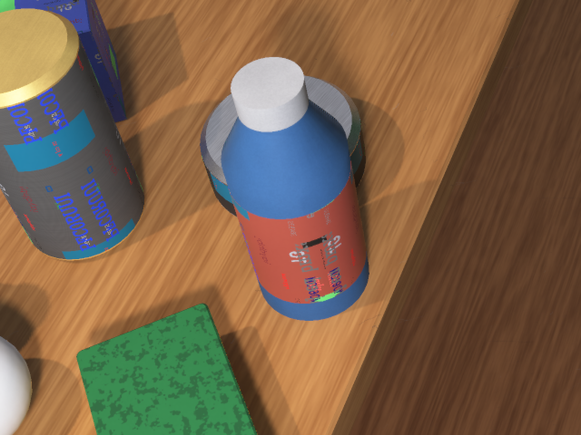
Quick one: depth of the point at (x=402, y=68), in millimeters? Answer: 605 mm
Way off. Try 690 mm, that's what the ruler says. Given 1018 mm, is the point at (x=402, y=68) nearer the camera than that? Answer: Yep
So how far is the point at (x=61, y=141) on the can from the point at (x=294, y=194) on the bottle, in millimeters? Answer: 140 mm
